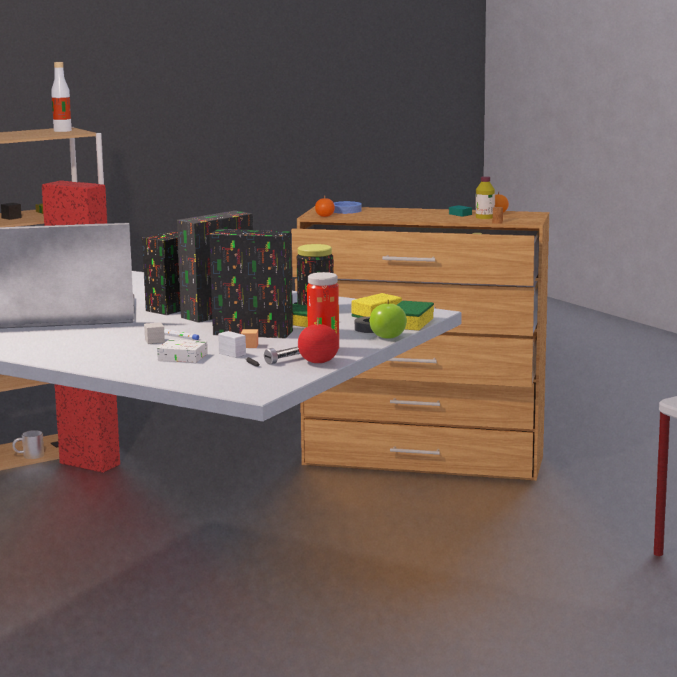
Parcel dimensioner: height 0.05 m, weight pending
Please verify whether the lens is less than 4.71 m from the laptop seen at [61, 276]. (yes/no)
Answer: yes
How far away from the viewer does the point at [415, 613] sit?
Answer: approximately 3.82 m
